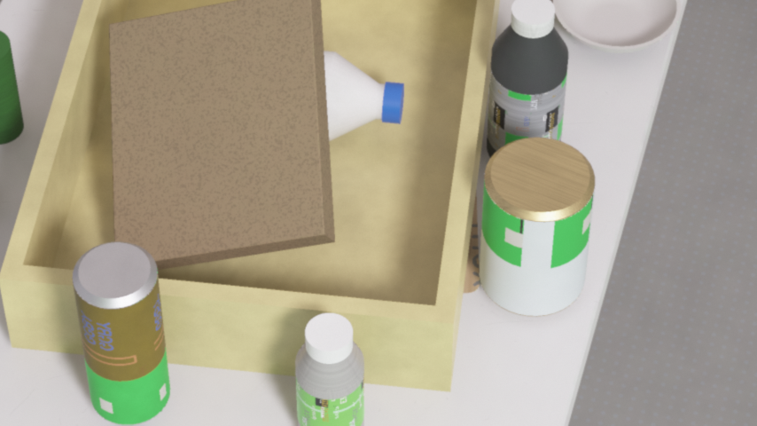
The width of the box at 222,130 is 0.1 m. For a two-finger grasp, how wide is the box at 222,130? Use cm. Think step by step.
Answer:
True size = 10.0 cm (as stated)
There's nothing to calculate: the width is 10.0 cm.
